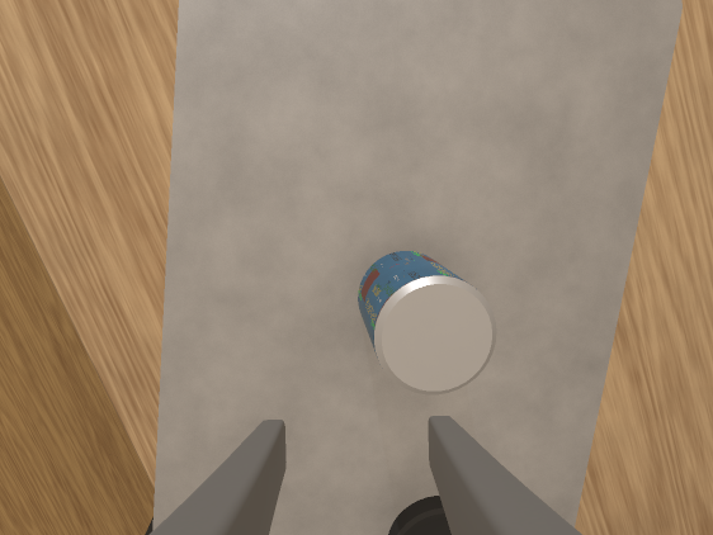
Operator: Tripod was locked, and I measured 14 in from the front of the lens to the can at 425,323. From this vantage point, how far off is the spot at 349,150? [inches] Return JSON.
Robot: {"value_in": 18}
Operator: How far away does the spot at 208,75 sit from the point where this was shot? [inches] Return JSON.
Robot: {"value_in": 17.1}
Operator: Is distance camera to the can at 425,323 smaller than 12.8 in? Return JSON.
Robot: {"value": false}
